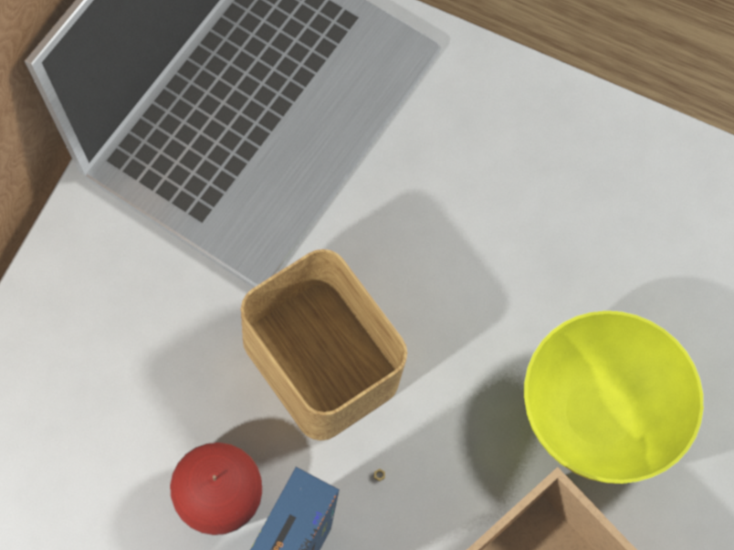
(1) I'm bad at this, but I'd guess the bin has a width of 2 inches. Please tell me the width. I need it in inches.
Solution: 5 inches
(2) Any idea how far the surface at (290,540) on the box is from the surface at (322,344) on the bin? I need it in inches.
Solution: 11 inches
